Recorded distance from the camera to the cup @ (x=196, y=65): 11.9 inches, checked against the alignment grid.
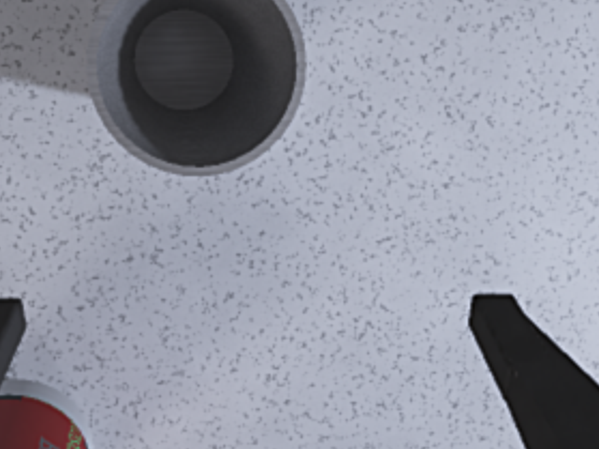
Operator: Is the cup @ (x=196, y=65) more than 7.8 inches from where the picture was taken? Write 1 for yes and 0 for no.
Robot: 1
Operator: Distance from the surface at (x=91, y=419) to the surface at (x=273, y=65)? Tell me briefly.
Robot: 7.4 inches
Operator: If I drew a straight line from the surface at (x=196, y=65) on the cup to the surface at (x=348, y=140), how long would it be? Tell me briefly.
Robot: Straight line: 2.9 inches.
